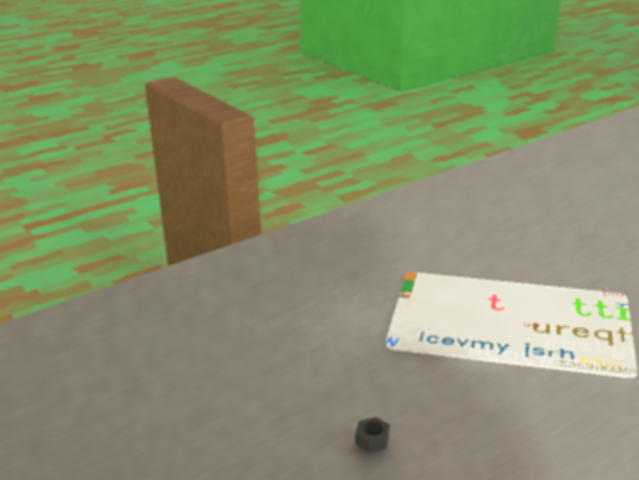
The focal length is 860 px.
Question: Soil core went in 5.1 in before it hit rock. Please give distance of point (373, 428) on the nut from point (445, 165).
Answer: approximately 86 in

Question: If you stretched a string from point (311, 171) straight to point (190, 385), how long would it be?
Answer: approximately 82.9 in

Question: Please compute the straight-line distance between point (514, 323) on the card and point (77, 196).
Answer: approximately 81.4 in

